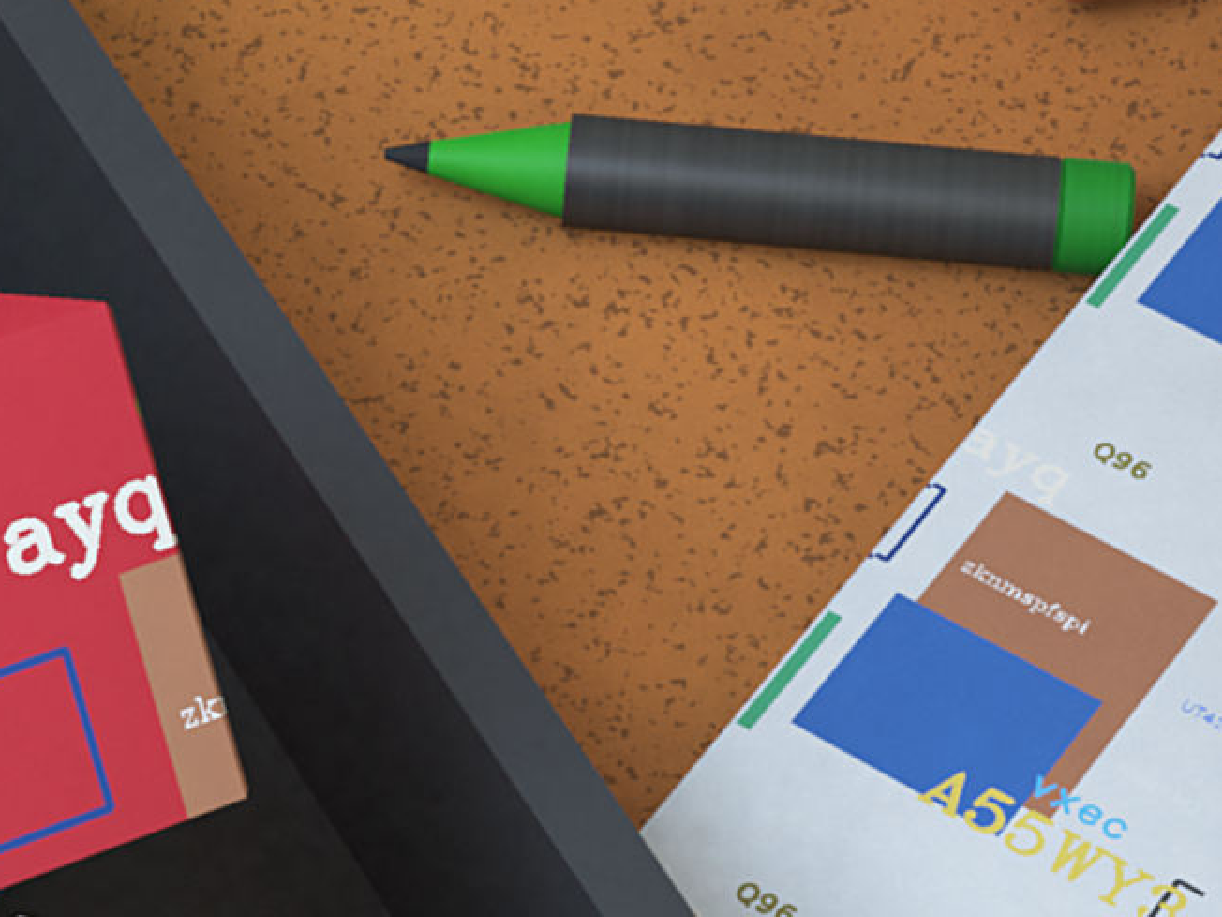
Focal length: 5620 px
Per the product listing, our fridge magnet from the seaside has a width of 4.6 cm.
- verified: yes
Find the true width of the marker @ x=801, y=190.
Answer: roughly 1.8 cm
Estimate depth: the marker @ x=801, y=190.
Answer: roughly 90.1 cm
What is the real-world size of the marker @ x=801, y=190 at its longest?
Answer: roughly 12.1 cm
